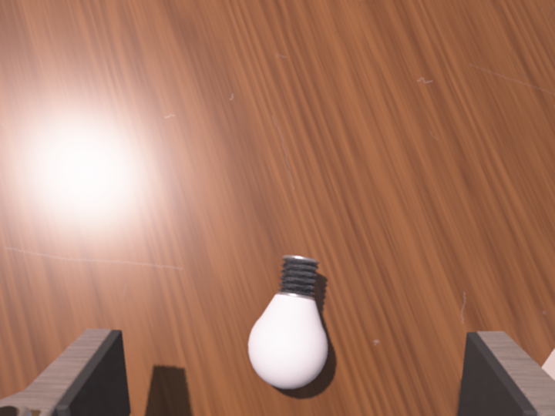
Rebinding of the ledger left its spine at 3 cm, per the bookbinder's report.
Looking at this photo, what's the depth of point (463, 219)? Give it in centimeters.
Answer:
about 16 cm
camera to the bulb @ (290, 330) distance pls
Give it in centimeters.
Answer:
about 12.4 cm
